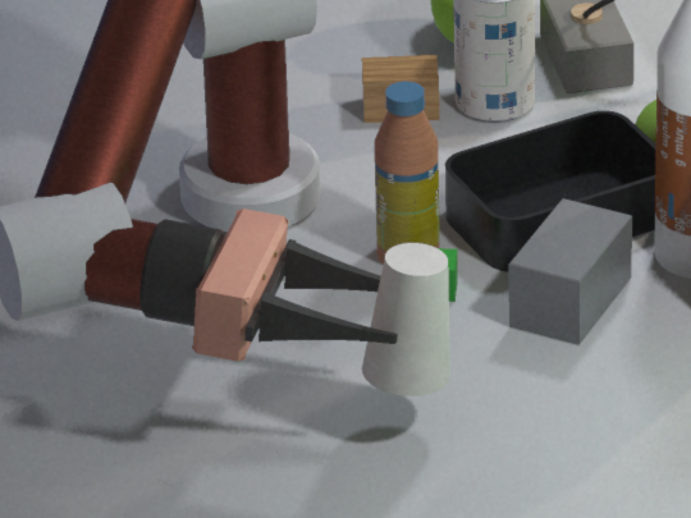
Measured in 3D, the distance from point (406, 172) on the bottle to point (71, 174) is 0.9 feet.
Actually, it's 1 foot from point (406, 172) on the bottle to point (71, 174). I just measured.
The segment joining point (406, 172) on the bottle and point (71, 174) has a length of 1 foot.
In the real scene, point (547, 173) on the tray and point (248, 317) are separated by 1.5 feet, point to point.
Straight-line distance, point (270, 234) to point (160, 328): 0.6 feet.
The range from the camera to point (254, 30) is 12.7 feet.
